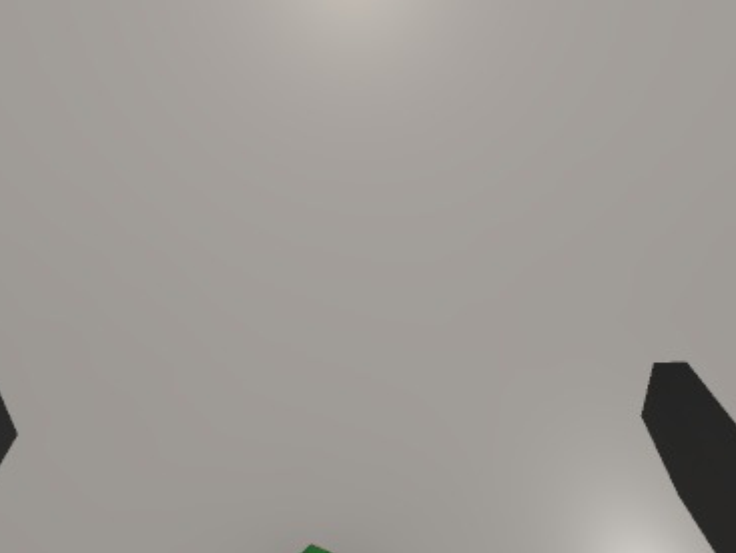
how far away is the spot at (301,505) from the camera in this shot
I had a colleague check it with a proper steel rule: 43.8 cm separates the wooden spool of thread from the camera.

15 cm

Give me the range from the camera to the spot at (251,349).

12.6 cm

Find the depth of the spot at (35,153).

10.4 cm

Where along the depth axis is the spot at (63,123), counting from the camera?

10.2 cm

